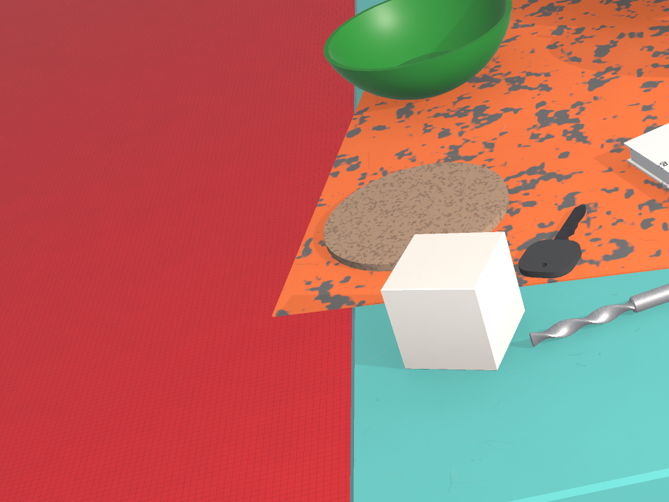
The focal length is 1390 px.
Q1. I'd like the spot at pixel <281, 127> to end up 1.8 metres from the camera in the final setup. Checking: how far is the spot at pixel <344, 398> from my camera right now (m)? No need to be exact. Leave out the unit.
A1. 1.74

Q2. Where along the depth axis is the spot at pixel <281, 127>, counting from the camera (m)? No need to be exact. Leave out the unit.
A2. 2.49

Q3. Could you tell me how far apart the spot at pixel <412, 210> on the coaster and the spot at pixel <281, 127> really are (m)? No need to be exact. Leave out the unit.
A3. 1.81

